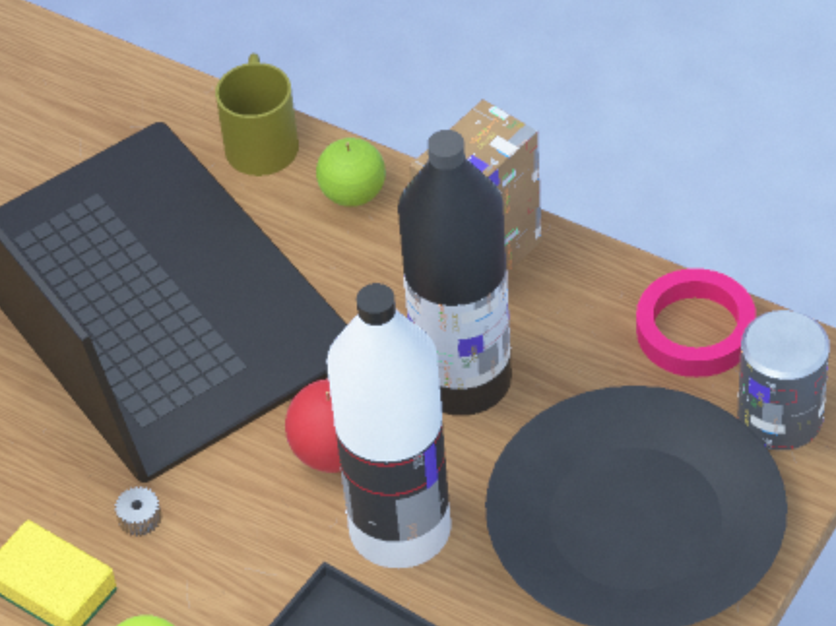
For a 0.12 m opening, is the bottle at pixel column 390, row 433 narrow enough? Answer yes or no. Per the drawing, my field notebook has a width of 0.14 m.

yes

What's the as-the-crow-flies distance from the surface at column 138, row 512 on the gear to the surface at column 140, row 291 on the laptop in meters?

0.25

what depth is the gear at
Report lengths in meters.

2.44

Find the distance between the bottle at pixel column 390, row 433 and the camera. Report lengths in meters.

2.26

